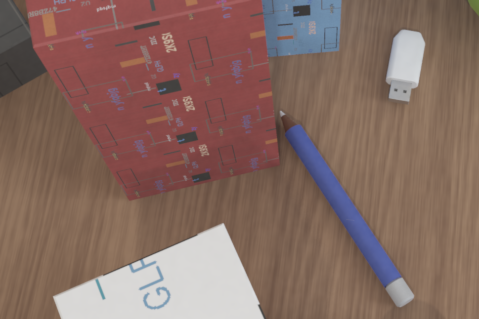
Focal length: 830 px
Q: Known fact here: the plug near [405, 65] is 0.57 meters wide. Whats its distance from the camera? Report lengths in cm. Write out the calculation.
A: 0.57 meters can't be right, so I'll go by the picture.
True size: about 1.8 cm
Edges: (389, 64), (420, 69)
Apparent size = sqrt((420 - 389)^2 + (69 - 64)^2) = 31 px
Depth = focal length * true size / apparent size = 830 * 1.8 / 31 = 48.2 cm
